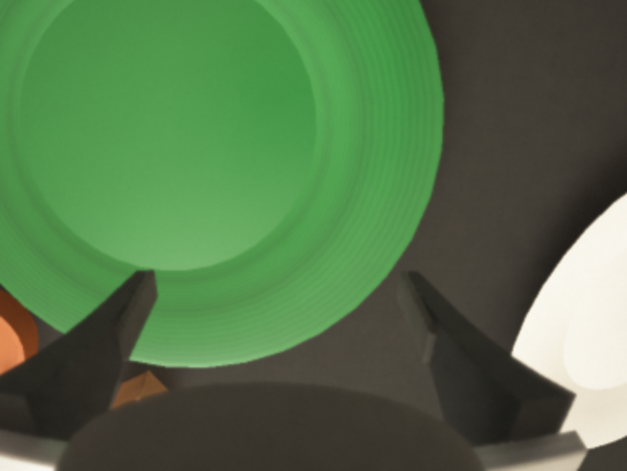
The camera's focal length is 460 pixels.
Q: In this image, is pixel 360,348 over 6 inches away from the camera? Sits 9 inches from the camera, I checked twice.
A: yes
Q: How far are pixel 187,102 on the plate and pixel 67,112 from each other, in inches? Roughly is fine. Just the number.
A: 2
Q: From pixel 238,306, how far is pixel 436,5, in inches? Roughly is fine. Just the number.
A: 6
